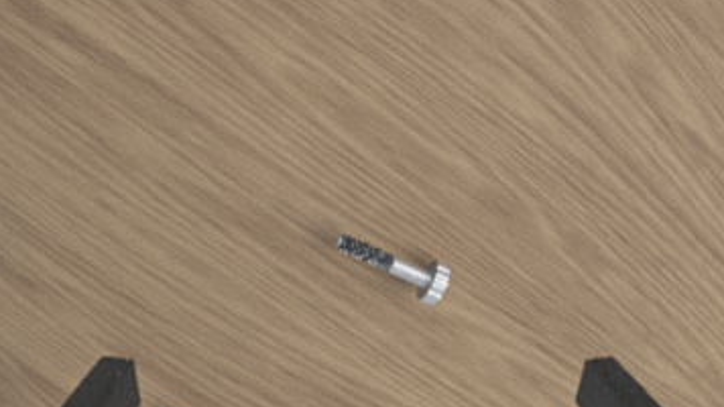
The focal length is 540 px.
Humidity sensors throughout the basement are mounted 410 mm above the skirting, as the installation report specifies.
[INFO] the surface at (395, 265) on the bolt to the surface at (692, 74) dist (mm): 123
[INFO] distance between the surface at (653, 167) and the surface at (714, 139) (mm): 29
